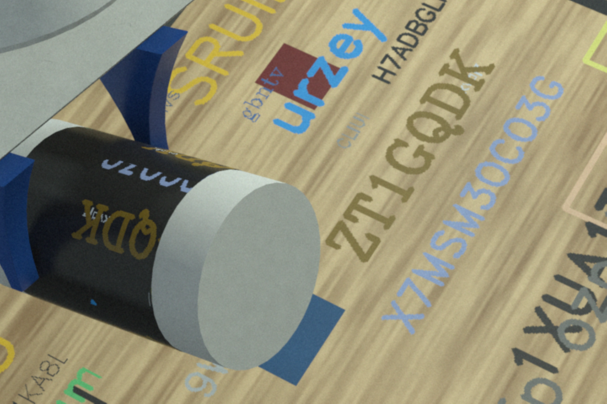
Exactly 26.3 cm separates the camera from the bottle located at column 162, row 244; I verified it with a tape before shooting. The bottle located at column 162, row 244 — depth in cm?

26.3 cm

